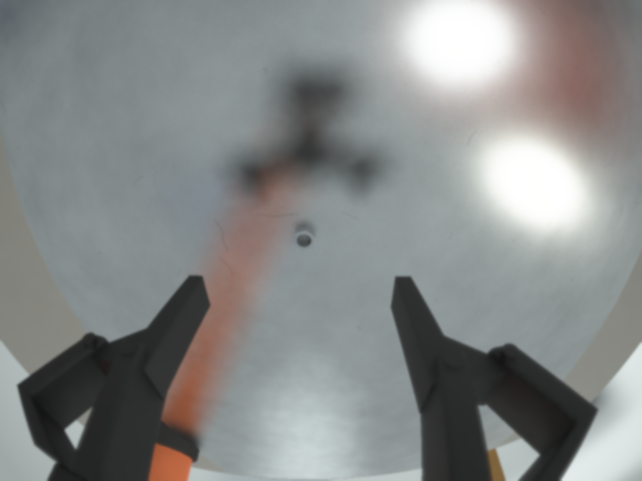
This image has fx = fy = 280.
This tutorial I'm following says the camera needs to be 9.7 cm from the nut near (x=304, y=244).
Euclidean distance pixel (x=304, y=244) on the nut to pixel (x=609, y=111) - 20.7 cm
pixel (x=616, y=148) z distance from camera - 10.4 cm
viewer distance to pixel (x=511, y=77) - 9.4 cm
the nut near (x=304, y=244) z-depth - 13.5 cm
